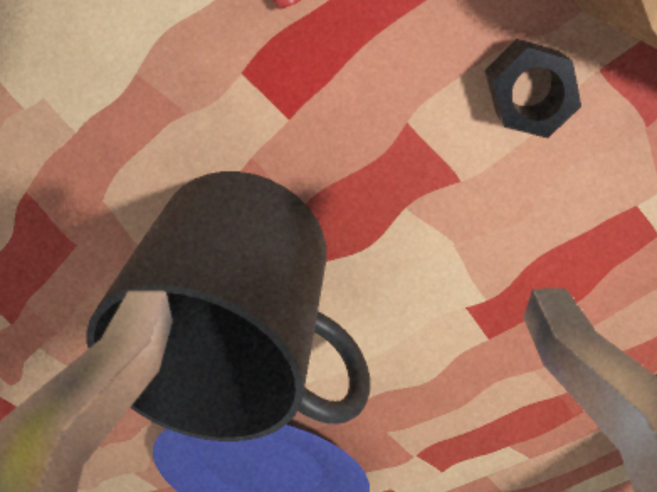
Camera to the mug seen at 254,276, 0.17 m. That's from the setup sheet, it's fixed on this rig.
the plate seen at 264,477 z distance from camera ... 0.351 m
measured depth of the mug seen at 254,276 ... 0.17 m
